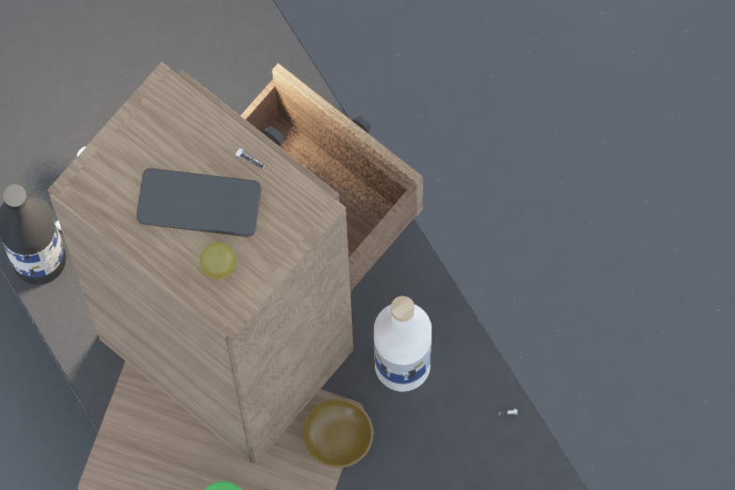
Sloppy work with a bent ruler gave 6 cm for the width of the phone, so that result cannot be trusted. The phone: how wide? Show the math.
Depth: about 386.7 cm
Edge pixels: (195, 229), (202, 174)
Apparent span = sqrt((202 - 195)^2 + (229 - 174)^2) = 55 px
Focal length: about 3300 px
Real span = depth * apparent span / focal length = 386.7 * 55 / 3300 = 6.4 cm
